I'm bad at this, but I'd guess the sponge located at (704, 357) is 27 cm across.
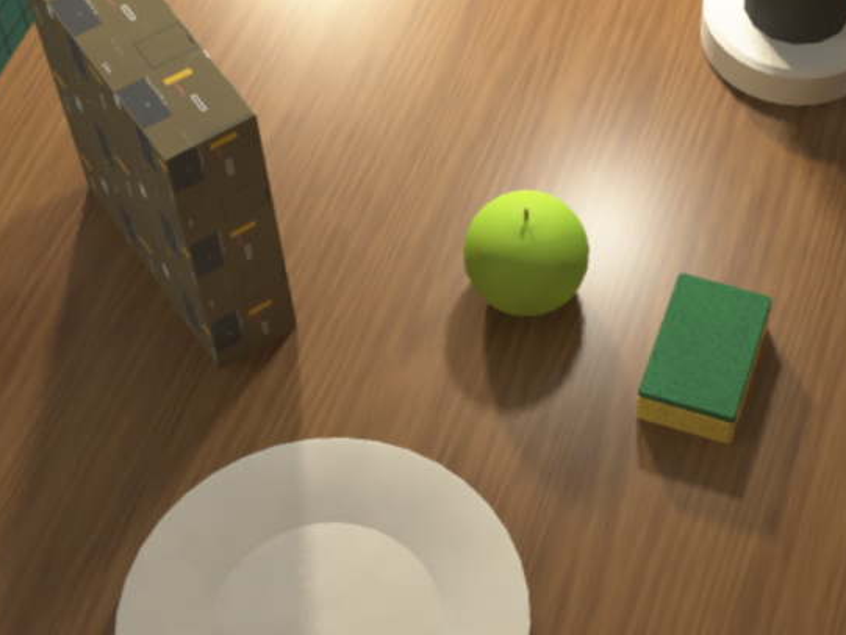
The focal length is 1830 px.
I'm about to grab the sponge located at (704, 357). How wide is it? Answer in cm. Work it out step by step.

Depth ≈ 108.6 cm
Edges: (656, 342), (751, 372)
Span in pixels = √((751 - 656)² + (372 - 342)²) = 100 px
Physical span = depth × span in pixels / focal length = 108.6 × 100 / 1830 = 5.9 cm
